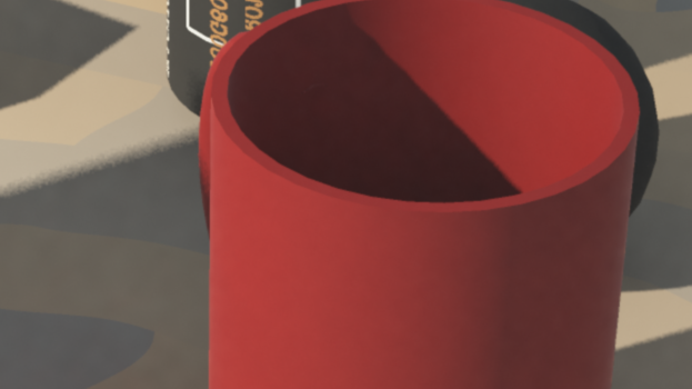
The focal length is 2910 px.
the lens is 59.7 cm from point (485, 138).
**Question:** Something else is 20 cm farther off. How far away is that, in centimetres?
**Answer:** 79.7 cm

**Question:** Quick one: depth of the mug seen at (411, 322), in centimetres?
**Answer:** around 53.1 cm

